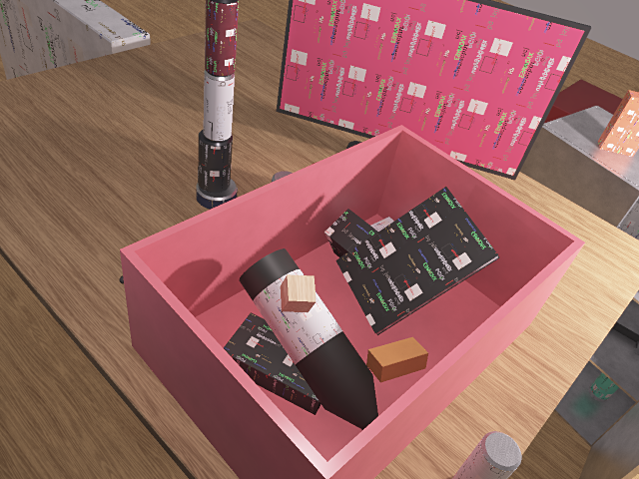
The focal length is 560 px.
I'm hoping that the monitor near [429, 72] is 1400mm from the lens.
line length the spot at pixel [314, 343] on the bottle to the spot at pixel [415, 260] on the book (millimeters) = 248
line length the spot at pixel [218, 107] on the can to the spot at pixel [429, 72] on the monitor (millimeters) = 453
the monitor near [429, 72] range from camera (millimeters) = 1155
